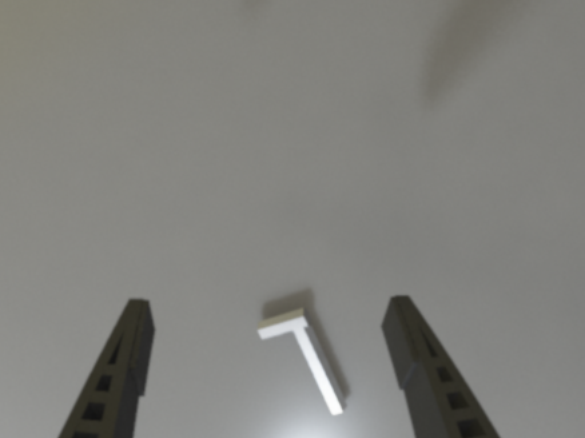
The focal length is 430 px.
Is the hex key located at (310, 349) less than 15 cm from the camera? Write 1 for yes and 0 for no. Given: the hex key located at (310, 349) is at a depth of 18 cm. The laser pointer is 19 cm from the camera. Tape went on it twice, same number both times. 0
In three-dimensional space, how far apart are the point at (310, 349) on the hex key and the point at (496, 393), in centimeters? It comes to 9 cm.
